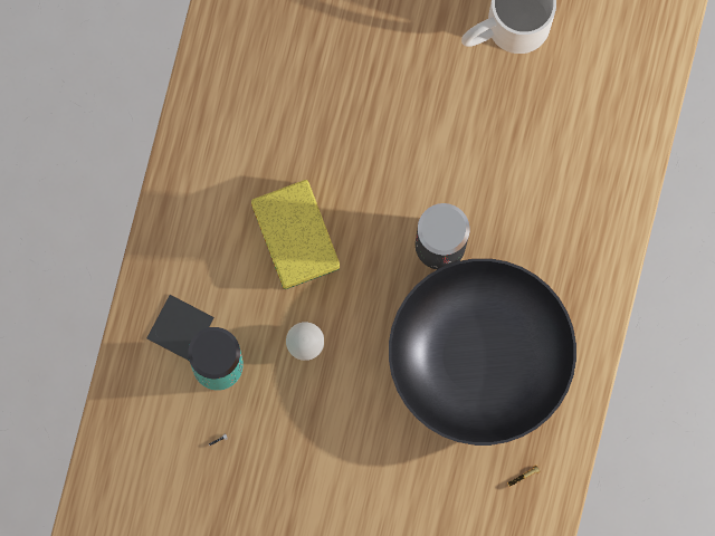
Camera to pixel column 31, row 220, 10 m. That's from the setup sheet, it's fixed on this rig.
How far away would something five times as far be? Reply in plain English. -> Going by the figure you gave, it's 50 m.
